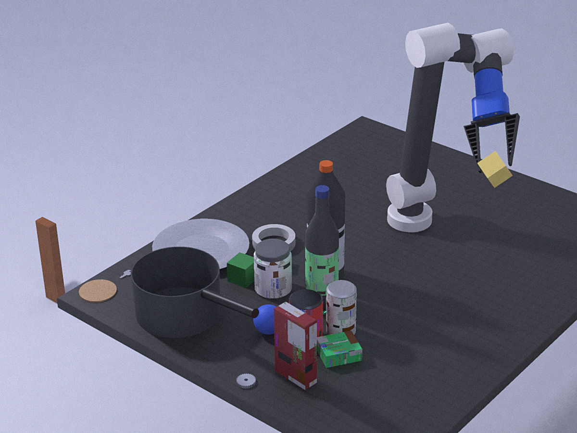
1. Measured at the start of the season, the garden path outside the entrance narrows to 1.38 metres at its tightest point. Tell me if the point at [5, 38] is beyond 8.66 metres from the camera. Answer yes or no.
No.
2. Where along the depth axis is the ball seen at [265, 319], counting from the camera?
2.75 metres.
